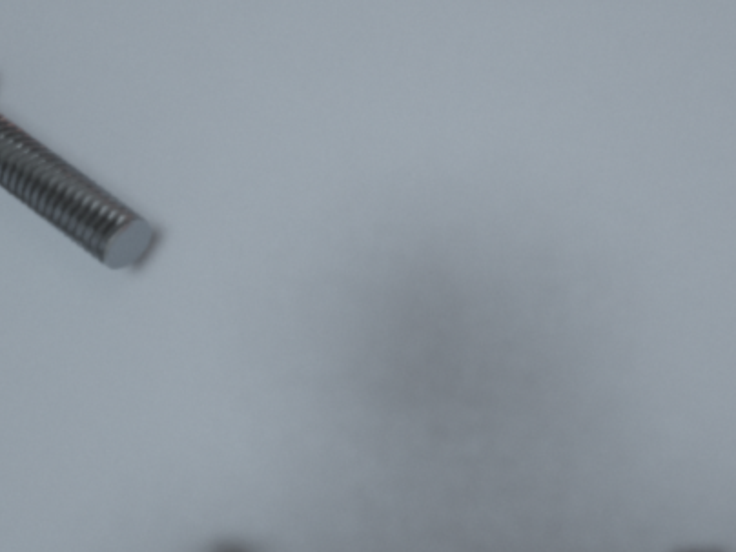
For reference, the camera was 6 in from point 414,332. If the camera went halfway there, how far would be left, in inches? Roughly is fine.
3 in.

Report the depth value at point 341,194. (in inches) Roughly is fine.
Roughly 6 in.

